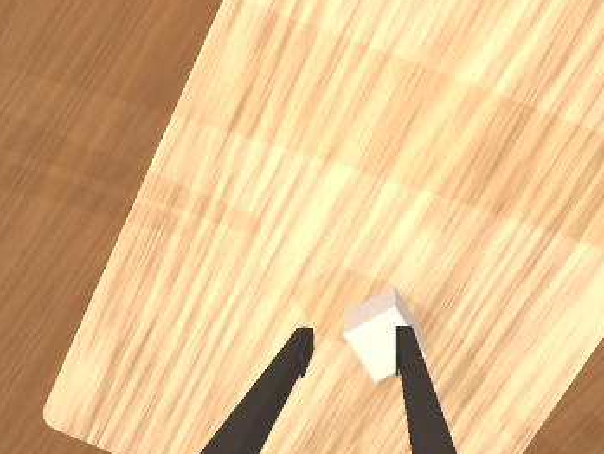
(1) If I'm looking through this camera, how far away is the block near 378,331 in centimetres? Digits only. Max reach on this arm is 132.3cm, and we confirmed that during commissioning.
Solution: 19.8
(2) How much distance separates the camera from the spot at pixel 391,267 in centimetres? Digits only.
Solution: 22
